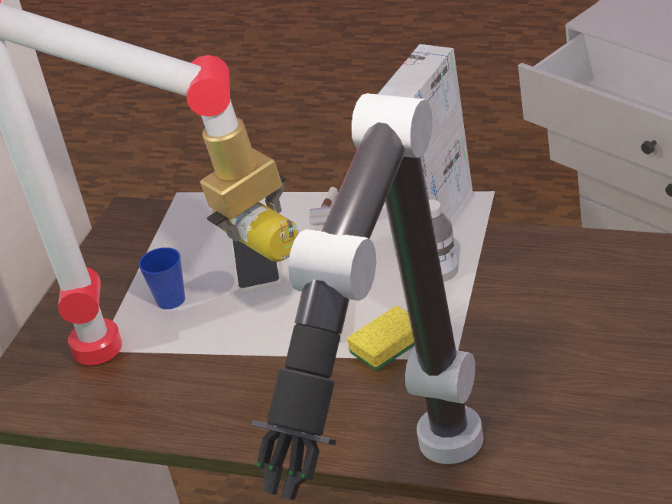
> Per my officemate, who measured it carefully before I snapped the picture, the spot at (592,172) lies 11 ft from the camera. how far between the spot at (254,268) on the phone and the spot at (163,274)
0.5 ft
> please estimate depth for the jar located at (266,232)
7.3 ft
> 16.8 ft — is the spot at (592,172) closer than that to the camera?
Yes
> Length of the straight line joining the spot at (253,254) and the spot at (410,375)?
1.9 ft
